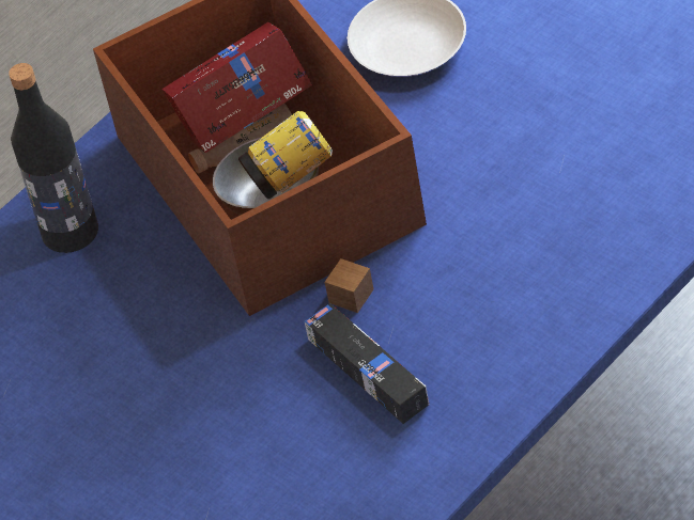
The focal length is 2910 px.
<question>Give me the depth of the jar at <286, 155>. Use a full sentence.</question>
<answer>The z-distance from the camera to the jar at <286, 155> is 11.9 ft.</answer>
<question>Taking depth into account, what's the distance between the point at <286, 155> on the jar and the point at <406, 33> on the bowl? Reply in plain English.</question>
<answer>Straight-line distance, the point at <286, 155> on the jar to the point at <406, 33> on the bowl: 1.3 ft.</answer>
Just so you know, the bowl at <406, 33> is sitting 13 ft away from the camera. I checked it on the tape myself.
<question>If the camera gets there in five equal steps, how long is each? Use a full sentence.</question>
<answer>It works out to 2.6 ft.</answer>
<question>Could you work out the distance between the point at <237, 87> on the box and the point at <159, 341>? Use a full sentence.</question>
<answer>A straight line from the point at <237, 87> on the box to the point at <159, 341> would be 1.2 ft long.</answer>
